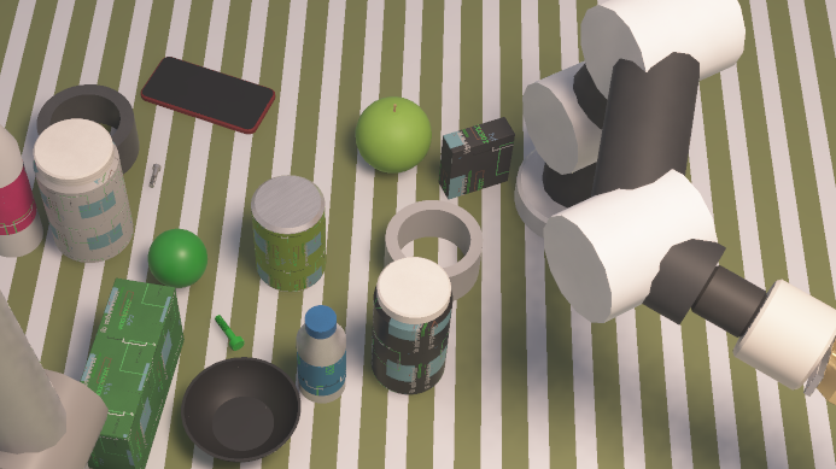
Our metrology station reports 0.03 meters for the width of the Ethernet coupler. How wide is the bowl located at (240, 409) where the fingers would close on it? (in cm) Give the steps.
Depth ≈ 135.6 cm
Opposite edges: (201, 449), (281, 369)
Size in the image = sqrt((281 - 201)^2 + (449 - 369)^2) = 113 px
Focal length ≈ 1390 px
Actual size = depth * size in the image / focal length = 135.6 * 113 / 1390 = 11.0 cm
